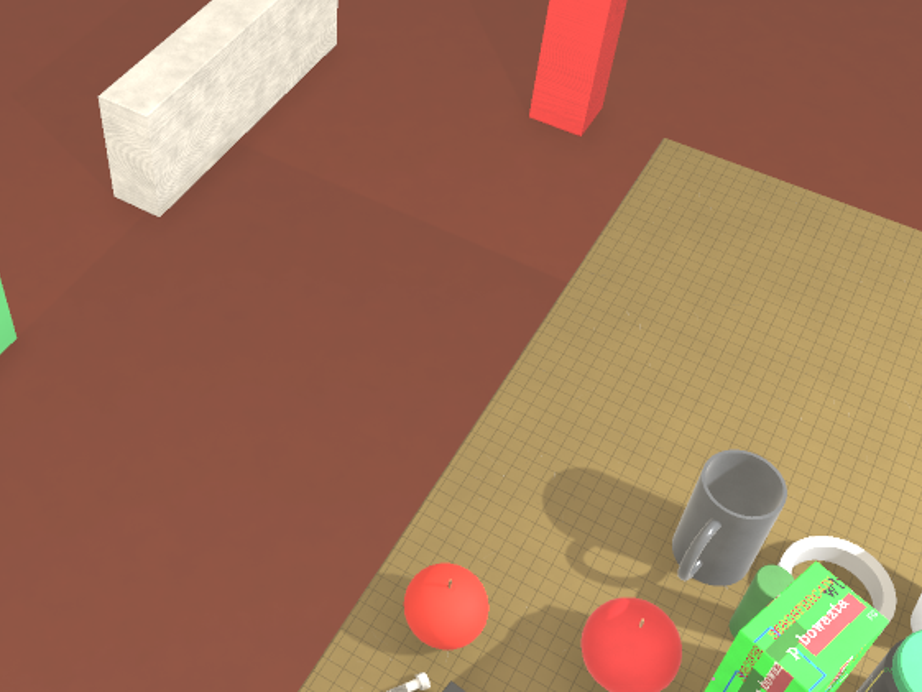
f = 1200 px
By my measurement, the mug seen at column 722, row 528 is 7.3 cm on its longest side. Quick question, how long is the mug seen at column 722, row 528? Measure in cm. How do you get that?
Actual size ≈ 7.3 cm (your figure)
There's nothing to calculate: the length is 7.3 cm.
